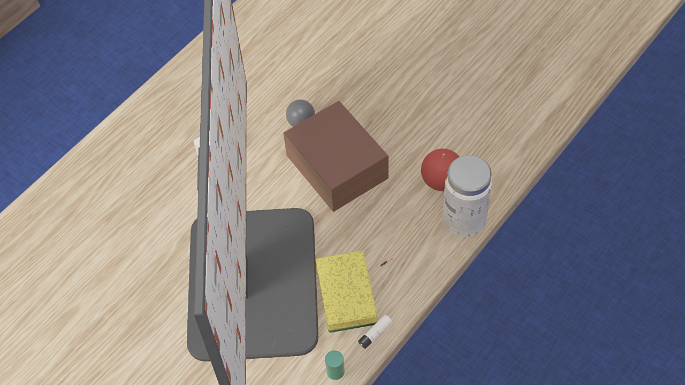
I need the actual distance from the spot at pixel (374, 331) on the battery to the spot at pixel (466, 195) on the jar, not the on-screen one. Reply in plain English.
It comes to 21 cm.
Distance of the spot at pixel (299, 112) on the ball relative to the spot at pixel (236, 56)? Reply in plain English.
~19.9 cm
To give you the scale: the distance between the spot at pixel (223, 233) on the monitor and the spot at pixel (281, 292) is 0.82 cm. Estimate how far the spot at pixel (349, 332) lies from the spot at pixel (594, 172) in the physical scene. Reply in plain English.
It's about 112.4 cm.
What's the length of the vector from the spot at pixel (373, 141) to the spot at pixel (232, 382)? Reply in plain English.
Straight line: 48.3 cm.
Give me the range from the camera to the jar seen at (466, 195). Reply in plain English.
Approximately 133.1 cm.
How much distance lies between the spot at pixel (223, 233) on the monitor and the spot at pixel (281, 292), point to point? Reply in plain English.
0.82 cm can't be right. It looks like about 31.6 cm.
